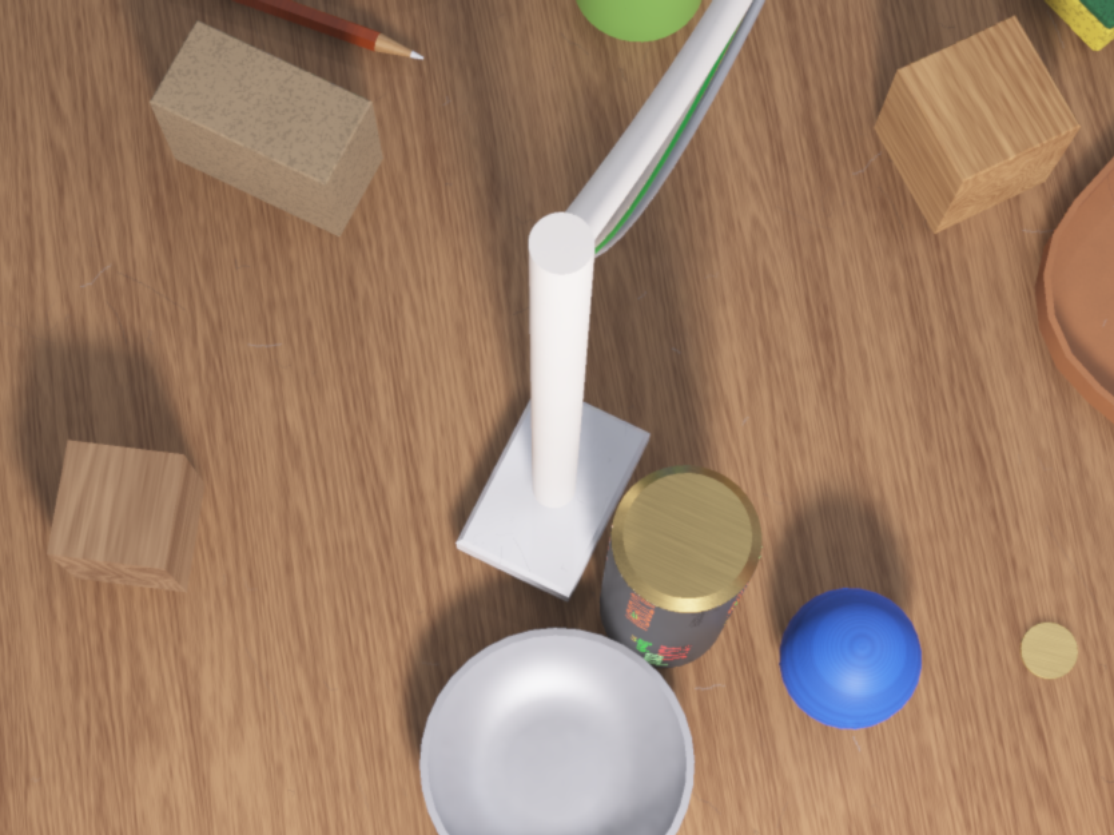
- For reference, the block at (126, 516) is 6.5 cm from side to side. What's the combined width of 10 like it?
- 65 cm
